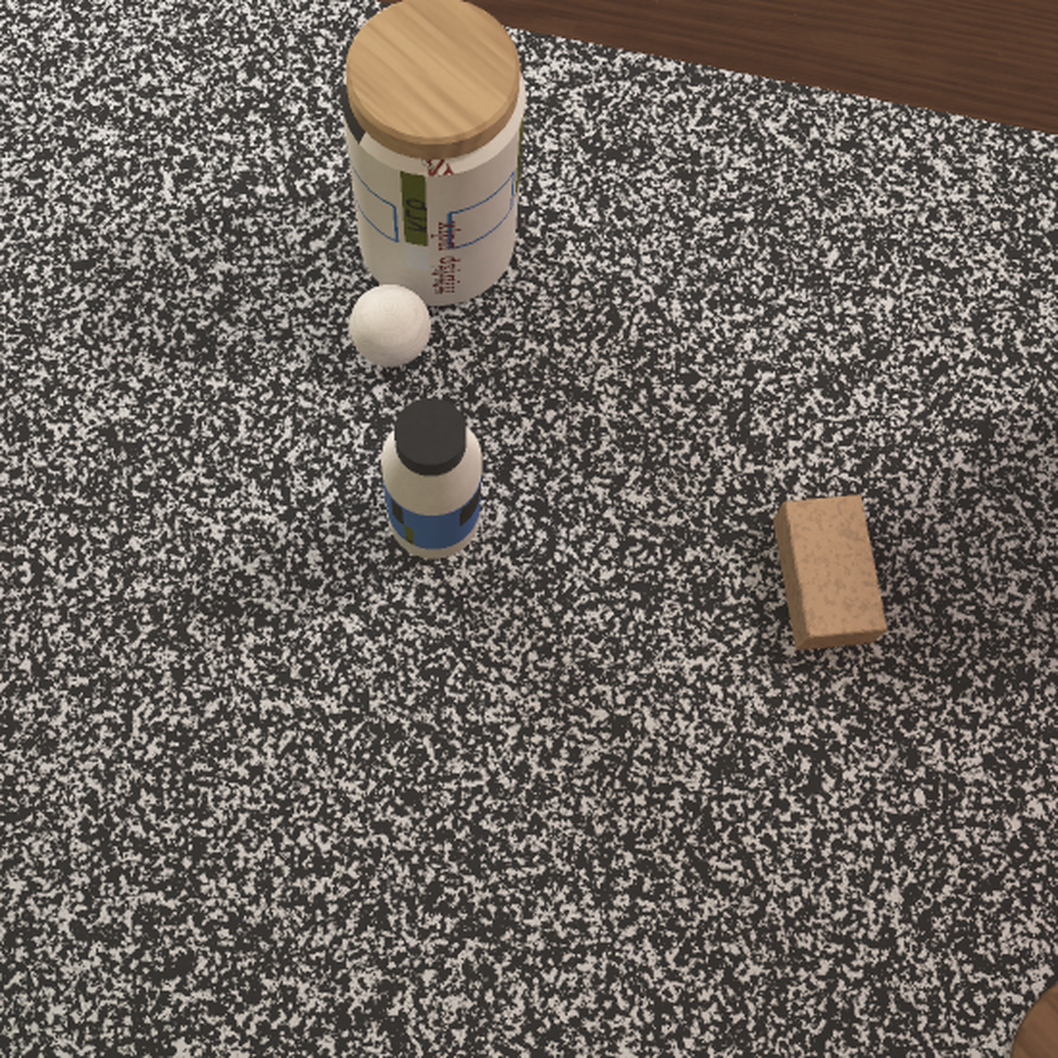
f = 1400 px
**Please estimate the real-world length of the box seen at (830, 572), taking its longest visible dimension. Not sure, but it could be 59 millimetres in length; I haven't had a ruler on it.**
69 millimetres.

